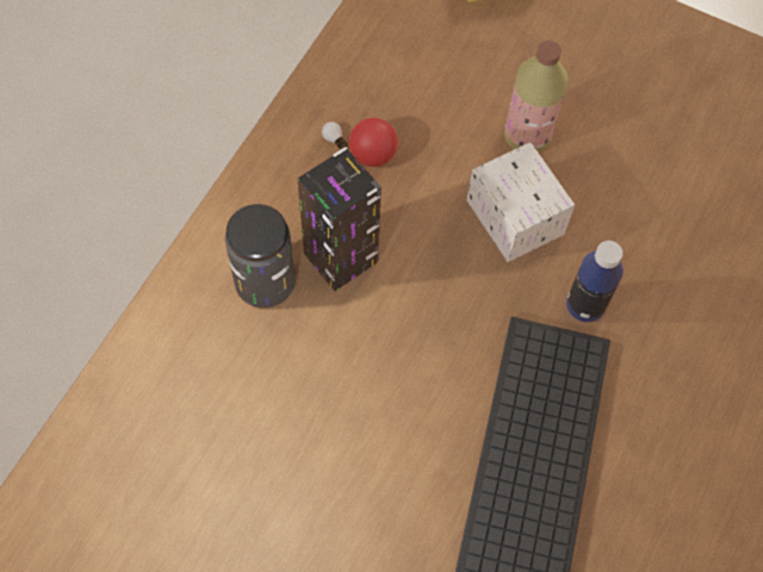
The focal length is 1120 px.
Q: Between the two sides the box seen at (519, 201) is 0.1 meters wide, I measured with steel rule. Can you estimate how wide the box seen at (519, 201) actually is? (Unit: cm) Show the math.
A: Real size = 10.0 cm (as stated)
There's nothing to calculate: the width is 10.0 cm.
